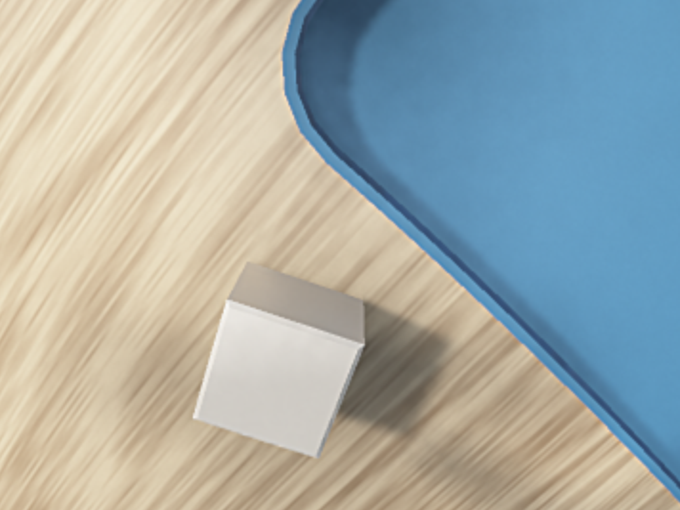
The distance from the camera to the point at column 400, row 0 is 14.8 centimetres.
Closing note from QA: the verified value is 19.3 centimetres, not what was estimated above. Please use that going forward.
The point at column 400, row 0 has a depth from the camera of 19.3 centimetres.
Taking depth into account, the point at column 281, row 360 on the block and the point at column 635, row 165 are 12.8 centimetres apart.
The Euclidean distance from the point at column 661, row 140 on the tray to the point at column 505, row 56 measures 5.8 centimetres.
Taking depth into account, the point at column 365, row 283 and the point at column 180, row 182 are 6.9 centimetres apart.
